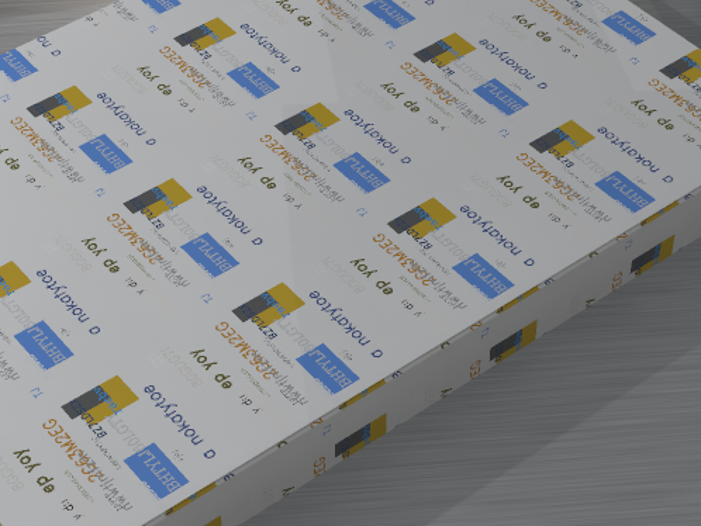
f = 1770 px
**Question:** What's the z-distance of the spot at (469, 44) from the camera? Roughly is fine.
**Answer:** About 21 inches

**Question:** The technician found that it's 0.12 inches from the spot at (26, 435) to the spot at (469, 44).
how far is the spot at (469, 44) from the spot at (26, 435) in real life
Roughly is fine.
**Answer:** It looks closer to 7 inches, so I'd double-check that 0.12 inches.

